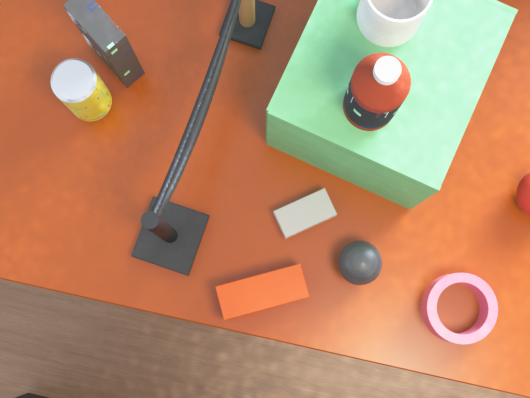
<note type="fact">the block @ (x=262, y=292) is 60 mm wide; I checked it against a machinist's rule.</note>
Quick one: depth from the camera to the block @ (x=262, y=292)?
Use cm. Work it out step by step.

Actual span = 6.0 cm, as given
Edges: (257, 274), (266, 308)
Apparent span = sqrt((266 - 257)^2 + (308 - 274)^2) = 35 px
Focal length ≈ 790 px
Distance = focal length * actual span / apparent span = 790 * 6.0 / 35 = 135.4 cm
